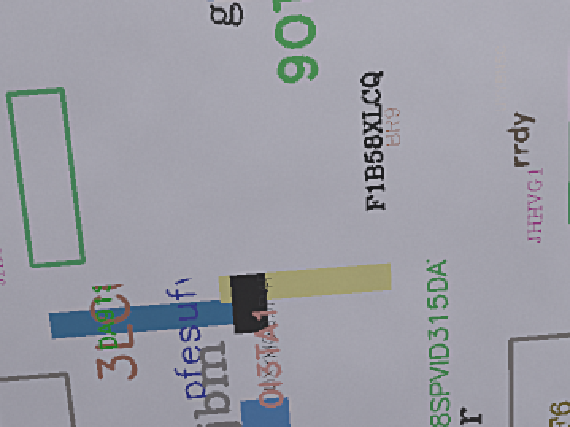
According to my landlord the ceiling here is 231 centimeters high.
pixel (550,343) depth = 23.8 centimeters
